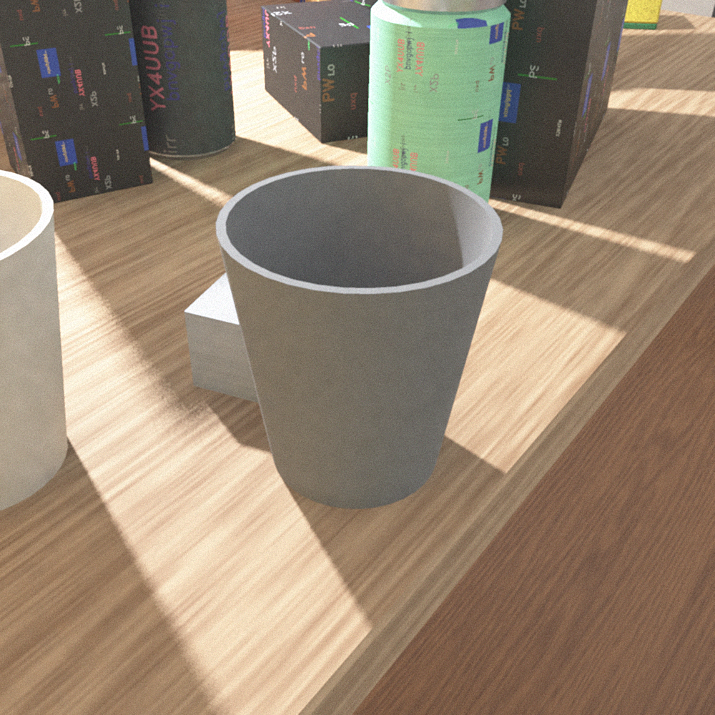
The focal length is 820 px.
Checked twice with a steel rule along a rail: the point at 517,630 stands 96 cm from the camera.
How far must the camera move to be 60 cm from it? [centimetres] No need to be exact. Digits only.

36

